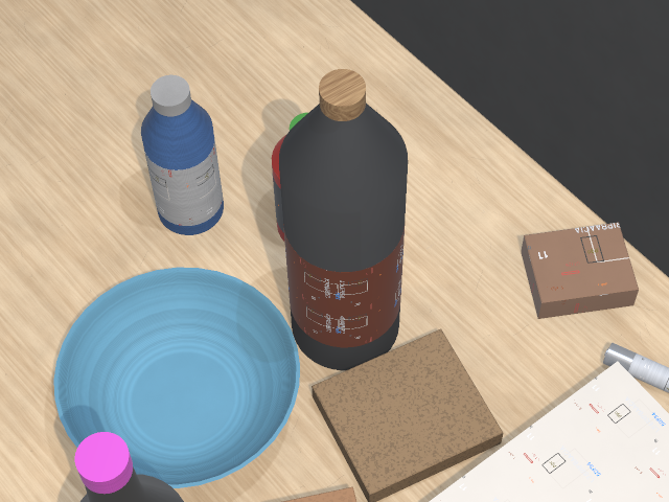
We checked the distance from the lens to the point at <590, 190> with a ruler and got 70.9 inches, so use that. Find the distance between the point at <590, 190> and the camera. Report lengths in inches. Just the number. 70.9
